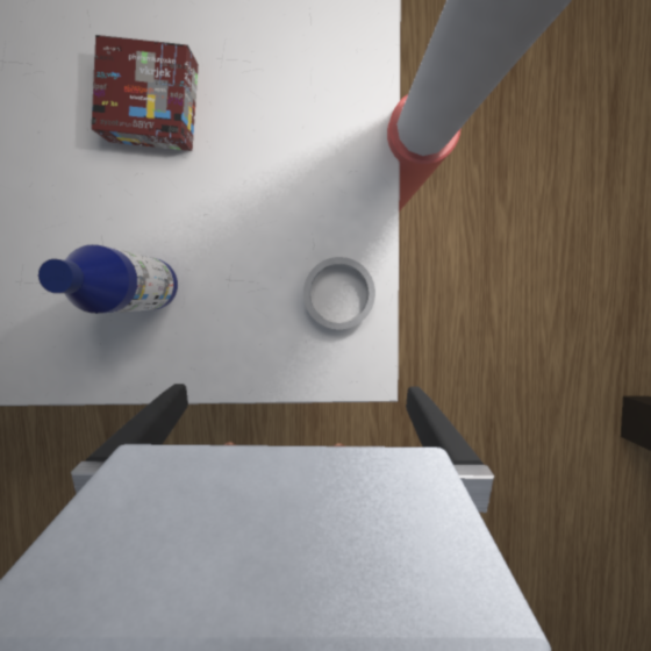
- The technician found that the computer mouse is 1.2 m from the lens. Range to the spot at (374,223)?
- 0.458 m
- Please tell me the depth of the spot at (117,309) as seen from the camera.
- 0.363 m
